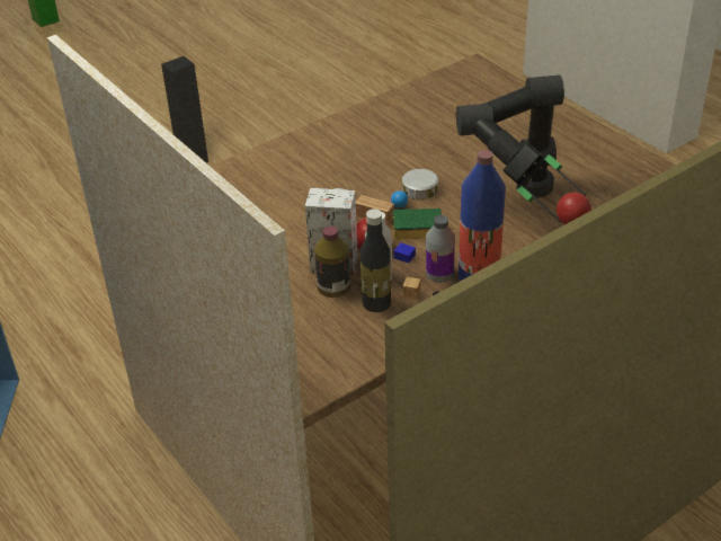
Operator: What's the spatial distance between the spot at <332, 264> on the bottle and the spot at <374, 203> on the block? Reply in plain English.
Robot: Just about 29 cm.
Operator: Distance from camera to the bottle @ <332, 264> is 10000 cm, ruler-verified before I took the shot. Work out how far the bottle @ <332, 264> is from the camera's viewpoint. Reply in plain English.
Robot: I think there's been a mix-up: it looks like 222 cm, not 10000 cm.
